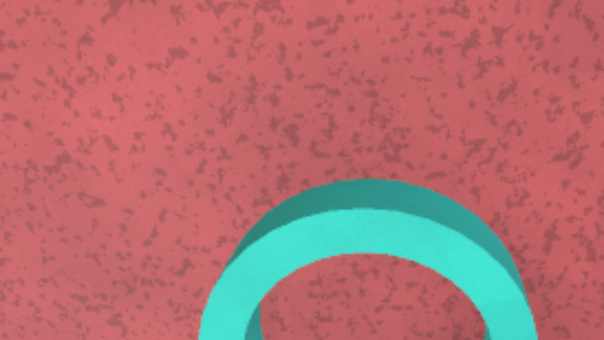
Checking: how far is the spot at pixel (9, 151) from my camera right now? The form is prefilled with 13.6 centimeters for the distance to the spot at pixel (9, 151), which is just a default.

The spot at pixel (9, 151) has a depth from the camera of 21.6 centimeters.

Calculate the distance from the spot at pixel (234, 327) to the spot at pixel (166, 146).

Taking depth into account, the spot at pixel (234, 327) and the spot at pixel (166, 146) are 5.8 centimeters apart.

